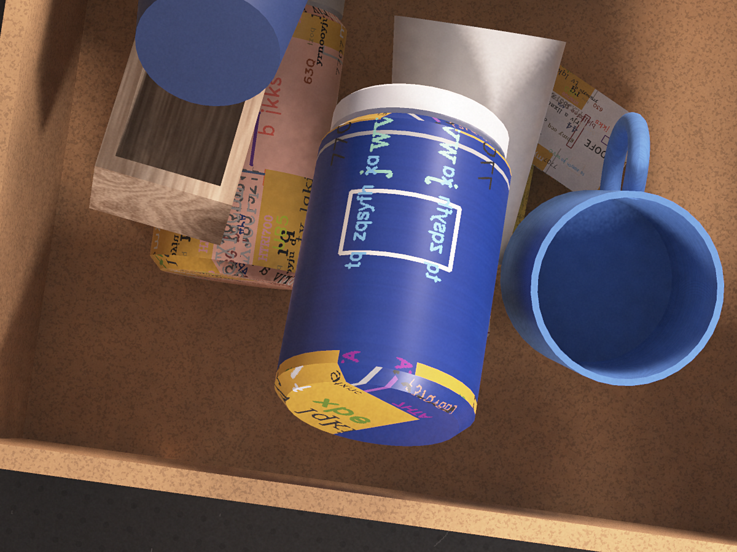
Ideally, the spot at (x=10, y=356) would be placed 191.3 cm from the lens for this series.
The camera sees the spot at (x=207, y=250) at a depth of 106.4 cm.
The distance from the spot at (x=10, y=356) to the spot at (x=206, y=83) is 20.1 cm.
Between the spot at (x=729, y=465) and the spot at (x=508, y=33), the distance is 26.8 cm.
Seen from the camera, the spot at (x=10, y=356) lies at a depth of 106.6 cm.
